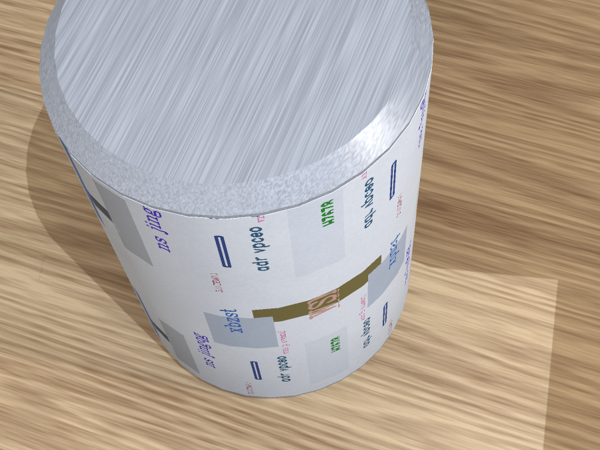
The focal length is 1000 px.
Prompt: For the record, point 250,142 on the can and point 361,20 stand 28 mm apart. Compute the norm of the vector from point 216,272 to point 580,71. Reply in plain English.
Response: Point 216,272 and point 580,71 are 143 mm apart.

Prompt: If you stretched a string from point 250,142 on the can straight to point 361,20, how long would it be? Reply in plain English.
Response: The Euclidean distance from point 250,142 on the can to point 361,20 measures 28 mm.

